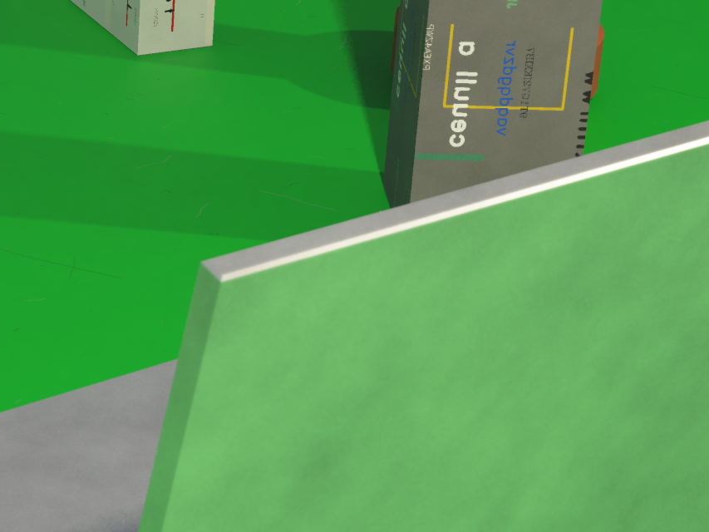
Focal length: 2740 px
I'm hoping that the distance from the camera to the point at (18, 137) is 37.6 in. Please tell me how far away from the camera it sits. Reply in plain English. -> The camera sees the point at (18, 137) at a depth of 48.5 in.
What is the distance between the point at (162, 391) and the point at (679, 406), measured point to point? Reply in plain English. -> The direct distance between the point at (162, 391) and the point at (679, 406) works out to 10.9 in.
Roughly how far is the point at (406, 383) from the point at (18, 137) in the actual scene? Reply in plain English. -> The segment joining the point at (406, 383) and the point at (18, 137) has a length of 22.8 in.
